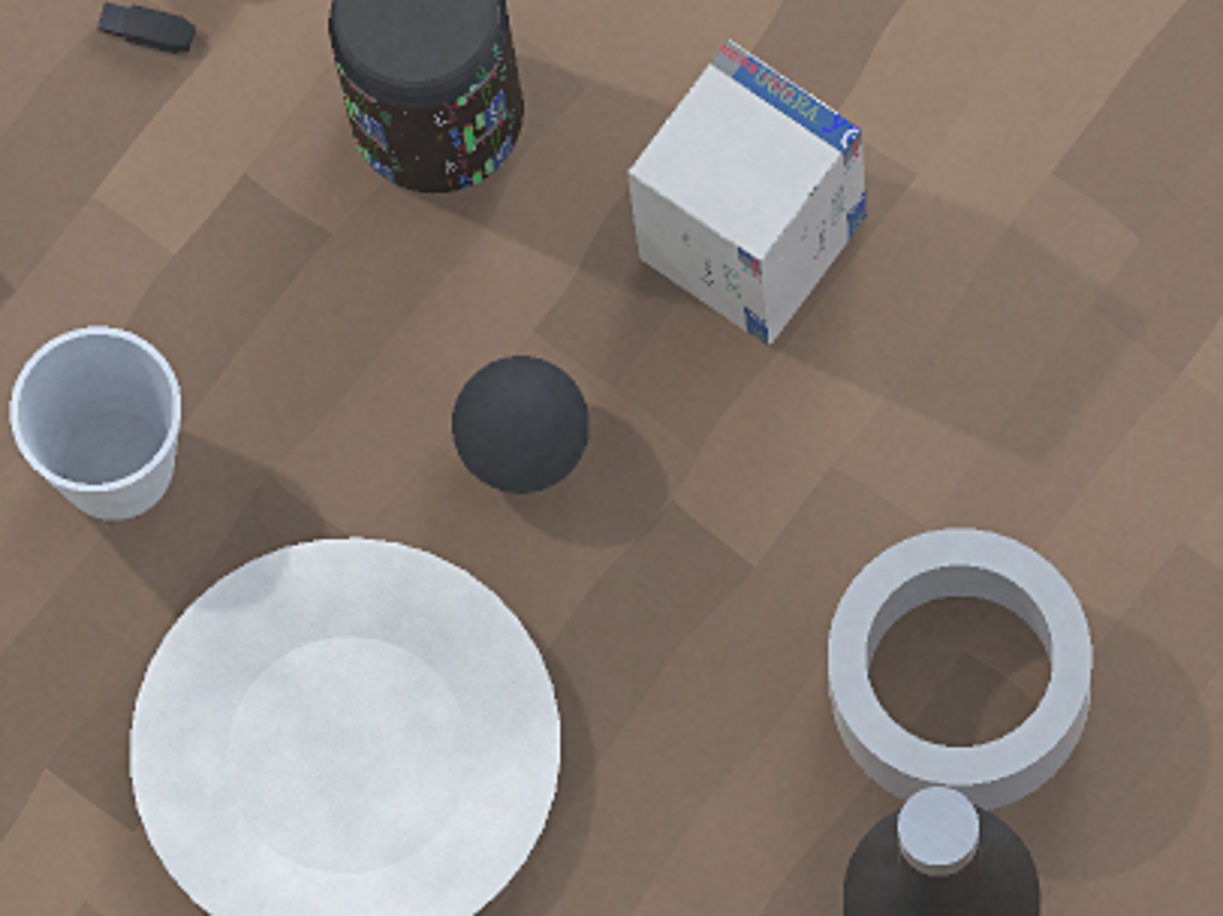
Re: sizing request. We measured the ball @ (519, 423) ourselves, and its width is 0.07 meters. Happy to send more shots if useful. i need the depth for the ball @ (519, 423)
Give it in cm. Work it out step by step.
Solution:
Actual size: about 7.0 cm (given)
Edge pixels: (453, 424), (588, 424)
Apparent size = 588 - 453 = 135 px
Focal length: about 8800 px
Depth = focal length * actual size / apparent size = 8800 * 7.0 / 135 = 456.3 cm
